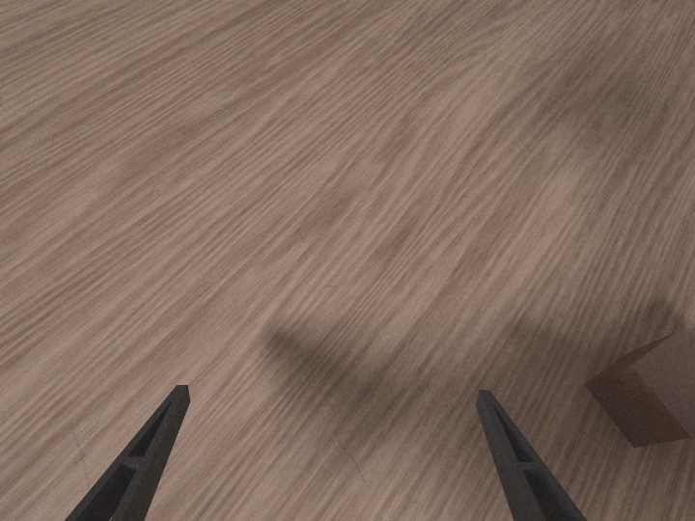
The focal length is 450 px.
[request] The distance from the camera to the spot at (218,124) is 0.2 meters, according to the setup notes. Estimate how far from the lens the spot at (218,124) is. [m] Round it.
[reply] 0.2 meters.
